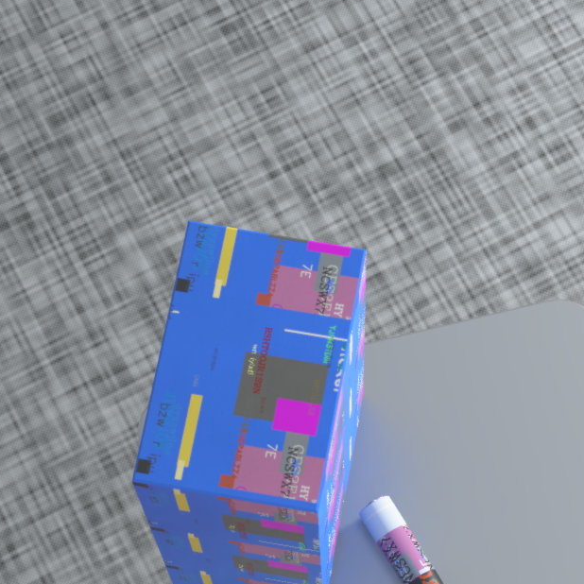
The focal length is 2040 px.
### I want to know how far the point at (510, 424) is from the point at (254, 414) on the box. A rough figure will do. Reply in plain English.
The vector from the point at (254, 414) on the box to the point at (510, 424) has a length of 8 inches.

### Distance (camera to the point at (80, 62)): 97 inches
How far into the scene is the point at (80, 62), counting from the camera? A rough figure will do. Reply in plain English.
Measured from the camera, the point at (80, 62) is 97 inches away.

